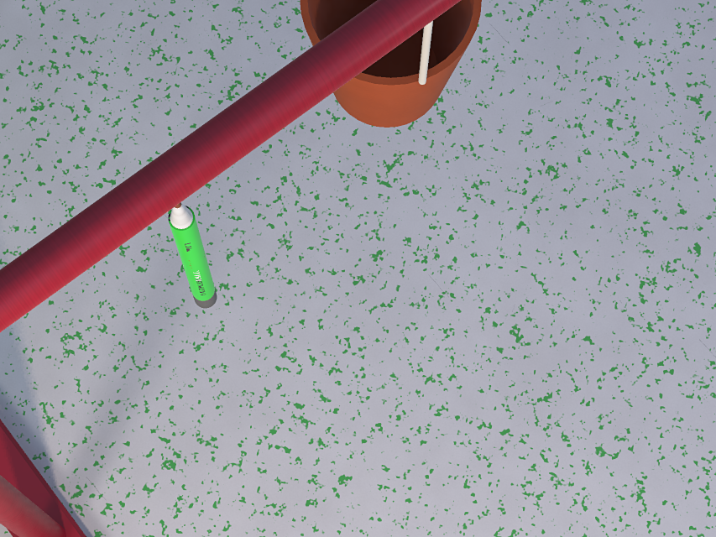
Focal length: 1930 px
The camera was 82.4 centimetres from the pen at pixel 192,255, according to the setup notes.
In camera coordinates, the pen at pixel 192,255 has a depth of 82.4 centimetres.
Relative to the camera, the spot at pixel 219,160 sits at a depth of 73.3 centimetres.
